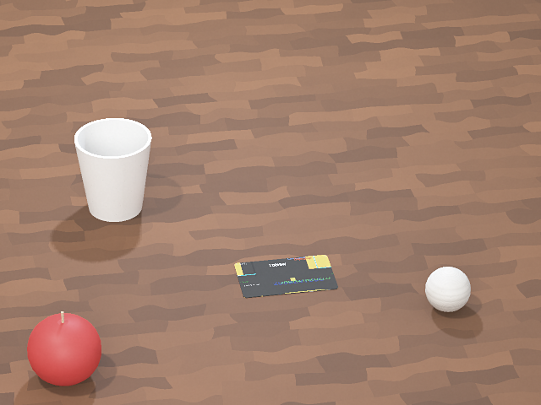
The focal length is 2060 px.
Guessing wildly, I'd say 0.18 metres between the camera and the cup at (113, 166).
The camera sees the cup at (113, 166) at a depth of 1.88 metres.
